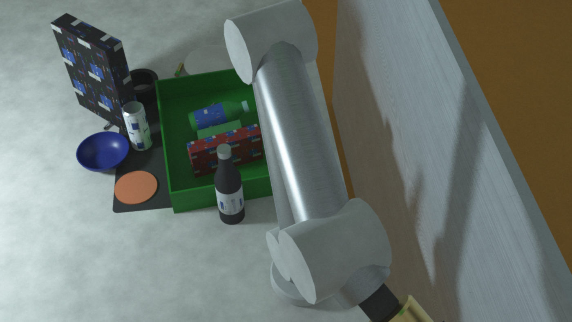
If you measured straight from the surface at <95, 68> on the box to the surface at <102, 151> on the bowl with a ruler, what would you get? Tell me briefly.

About 21.7 cm, straight-line.

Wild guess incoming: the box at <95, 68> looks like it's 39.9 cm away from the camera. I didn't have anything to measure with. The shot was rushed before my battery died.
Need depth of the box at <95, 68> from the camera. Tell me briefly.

Close to 153.4 cm.

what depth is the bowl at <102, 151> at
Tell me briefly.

It's about 161 cm away.

